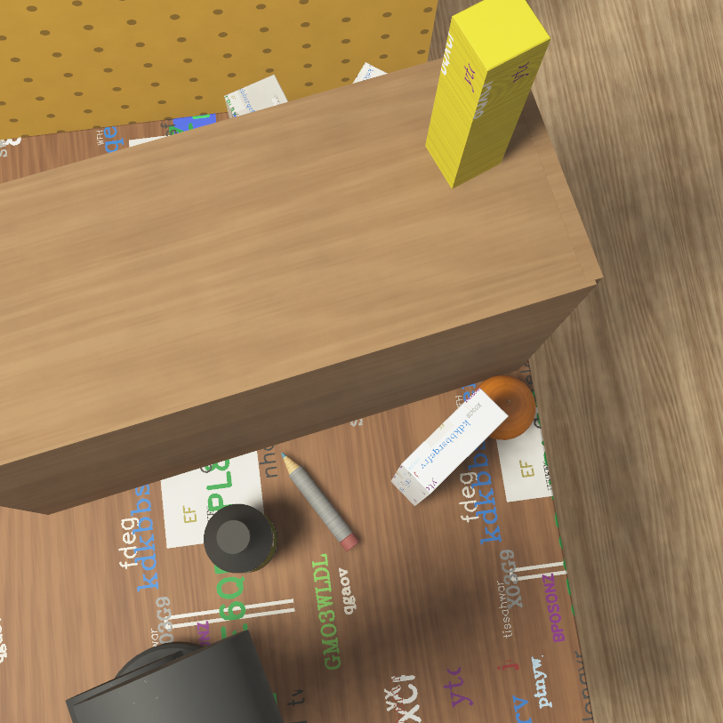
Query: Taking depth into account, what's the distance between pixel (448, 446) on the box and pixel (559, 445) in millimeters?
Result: 1043 mm
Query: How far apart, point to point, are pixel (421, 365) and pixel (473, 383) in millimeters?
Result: 224 mm
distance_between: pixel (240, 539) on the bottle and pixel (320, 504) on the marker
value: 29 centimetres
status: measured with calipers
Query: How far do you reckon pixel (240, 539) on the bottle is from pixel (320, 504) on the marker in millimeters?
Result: 290 mm
